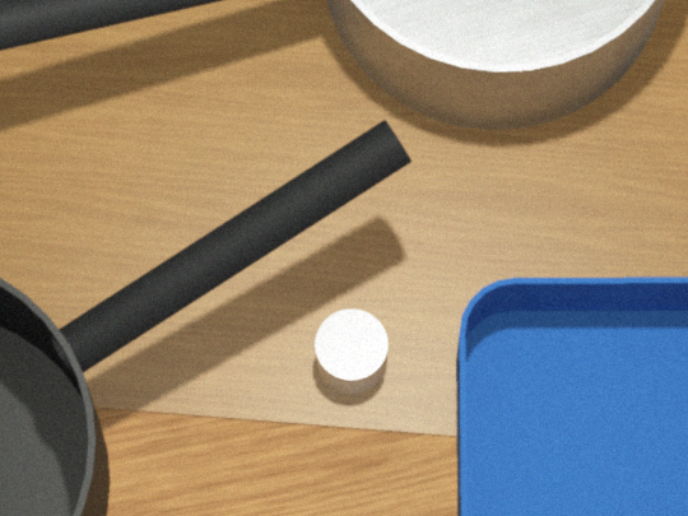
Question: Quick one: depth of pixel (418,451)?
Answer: 1.31 m.

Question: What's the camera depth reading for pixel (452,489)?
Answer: 1.31 m.

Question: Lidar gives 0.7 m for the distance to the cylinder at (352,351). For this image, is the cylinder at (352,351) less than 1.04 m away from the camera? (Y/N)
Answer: Y.

